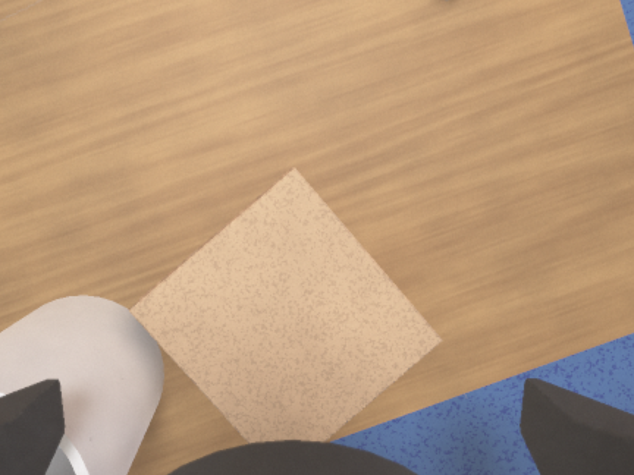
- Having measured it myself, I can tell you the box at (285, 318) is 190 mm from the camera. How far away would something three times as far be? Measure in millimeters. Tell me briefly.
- That comes to 570 mm.
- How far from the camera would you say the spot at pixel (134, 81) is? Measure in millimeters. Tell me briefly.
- Along the camera's viewing axis, the spot at pixel (134, 81) is 194 mm out.
